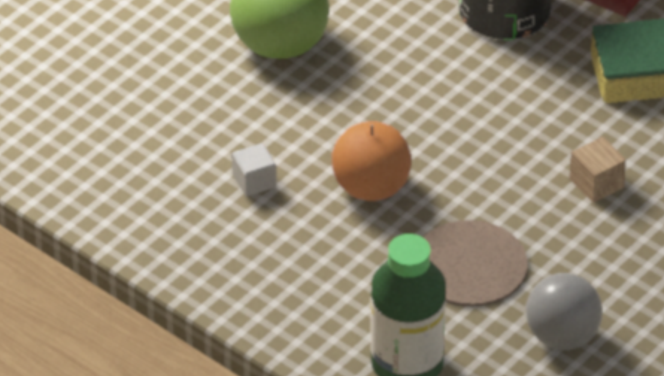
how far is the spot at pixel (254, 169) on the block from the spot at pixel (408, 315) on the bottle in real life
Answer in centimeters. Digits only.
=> 24
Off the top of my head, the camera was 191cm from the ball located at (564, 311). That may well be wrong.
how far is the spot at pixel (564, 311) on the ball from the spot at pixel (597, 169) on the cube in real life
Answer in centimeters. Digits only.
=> 17
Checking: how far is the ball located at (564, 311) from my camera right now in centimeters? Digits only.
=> 293
